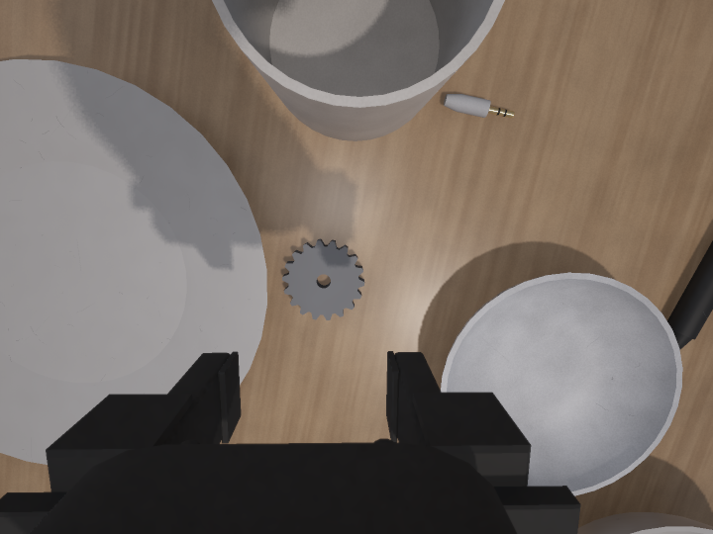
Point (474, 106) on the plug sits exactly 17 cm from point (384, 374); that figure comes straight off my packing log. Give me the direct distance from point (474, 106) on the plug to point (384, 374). 17 cm
